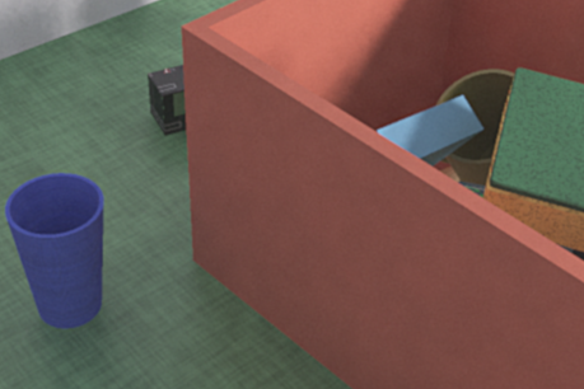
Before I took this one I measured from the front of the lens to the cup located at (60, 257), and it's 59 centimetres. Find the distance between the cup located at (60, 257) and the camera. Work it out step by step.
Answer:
Depth = 59.0 cm (as stated)
No estimate is needed, so the answer is 59.0 cm.
